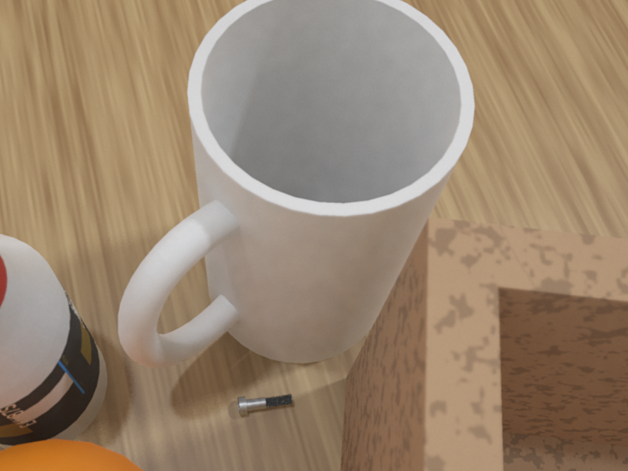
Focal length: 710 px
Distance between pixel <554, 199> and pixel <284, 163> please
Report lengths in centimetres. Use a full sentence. The distance from pixel <554, 199> to pixel <284, 163> is 11.3 cm.
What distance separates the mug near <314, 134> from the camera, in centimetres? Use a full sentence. Seen from the camera, the mug near <314, 134> lies at a depth of 23.5 cm.
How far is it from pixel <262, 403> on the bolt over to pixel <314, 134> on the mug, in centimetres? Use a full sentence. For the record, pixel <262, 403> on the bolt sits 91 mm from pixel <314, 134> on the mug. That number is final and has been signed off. As the crow flies, pixel <262, 403> on the bolt to pixel <314, 134> on the mug is 9.1 cm.
